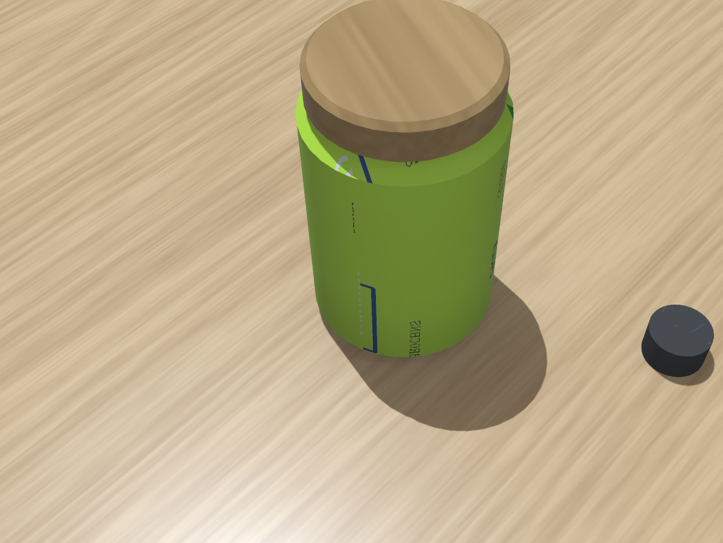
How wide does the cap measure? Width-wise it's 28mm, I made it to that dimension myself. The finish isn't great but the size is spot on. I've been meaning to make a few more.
28mm

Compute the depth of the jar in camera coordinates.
350mm

